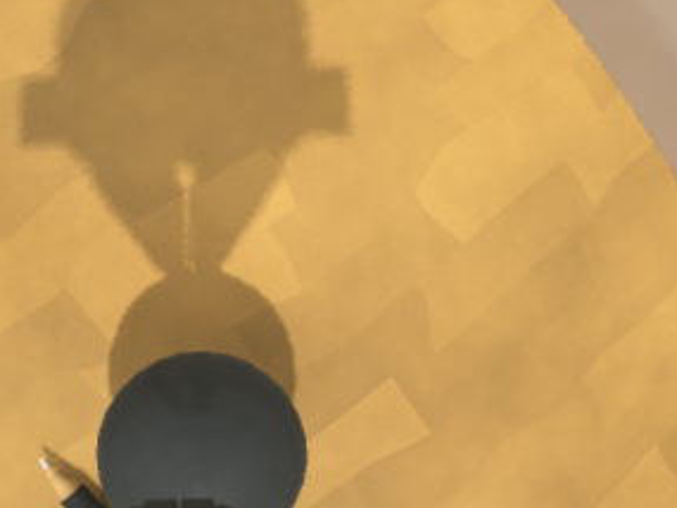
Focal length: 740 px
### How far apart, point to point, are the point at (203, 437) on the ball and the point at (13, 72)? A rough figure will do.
I'd say 14 centimeters.

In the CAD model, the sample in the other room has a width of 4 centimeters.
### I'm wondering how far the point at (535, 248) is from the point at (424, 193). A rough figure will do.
About 5 centimeters apart.

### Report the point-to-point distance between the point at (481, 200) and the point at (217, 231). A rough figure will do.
I'd say 9 centimeters.

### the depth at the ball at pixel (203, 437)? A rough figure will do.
18 centimeters or so.

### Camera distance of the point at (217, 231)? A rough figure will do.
I'd say 24 centimeters.

